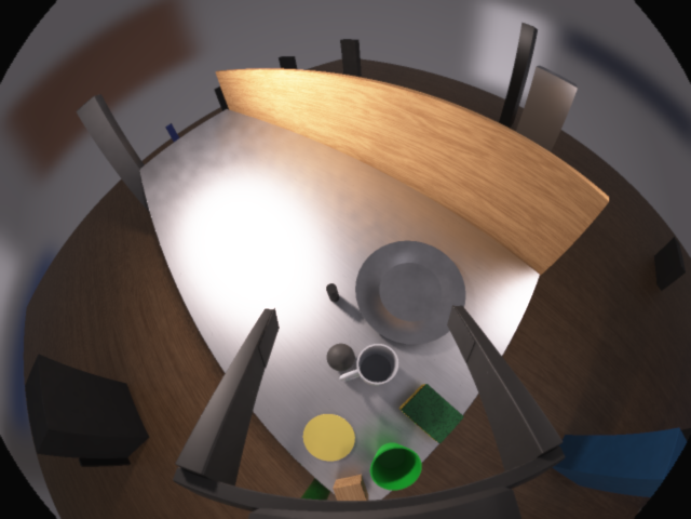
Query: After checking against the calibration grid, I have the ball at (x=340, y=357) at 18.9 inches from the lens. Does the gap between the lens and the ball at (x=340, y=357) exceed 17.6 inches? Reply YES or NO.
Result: YES
